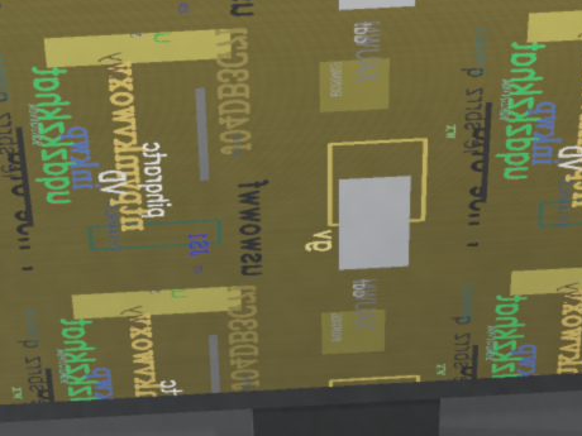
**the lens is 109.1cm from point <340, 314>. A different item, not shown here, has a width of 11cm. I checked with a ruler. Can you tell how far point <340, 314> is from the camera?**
109.1cm

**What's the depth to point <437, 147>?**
Approx. 102.4cm

